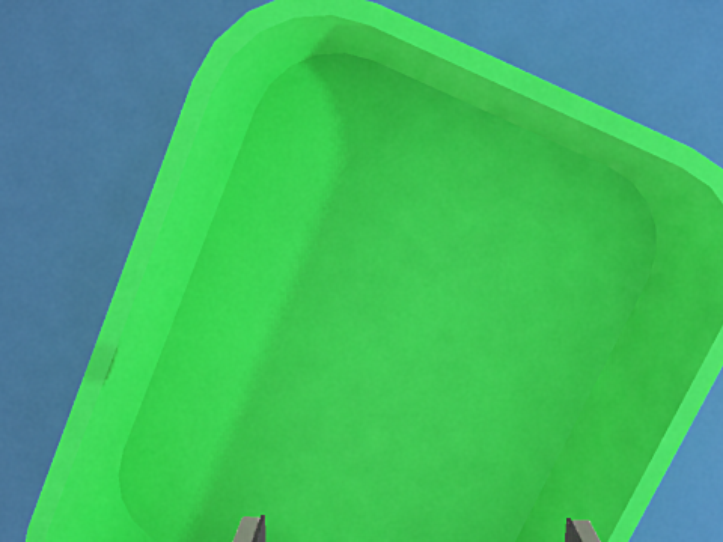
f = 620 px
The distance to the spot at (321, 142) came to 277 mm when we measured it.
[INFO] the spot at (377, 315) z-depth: 289 mm
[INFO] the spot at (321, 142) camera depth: 277 mm
